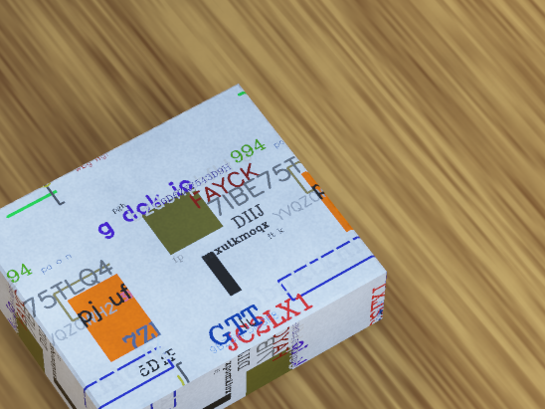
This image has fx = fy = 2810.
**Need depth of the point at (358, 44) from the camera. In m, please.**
0.816 meters

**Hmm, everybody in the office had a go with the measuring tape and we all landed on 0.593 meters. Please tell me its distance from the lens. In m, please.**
0.593 meters

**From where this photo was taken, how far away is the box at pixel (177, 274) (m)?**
0.539 meters

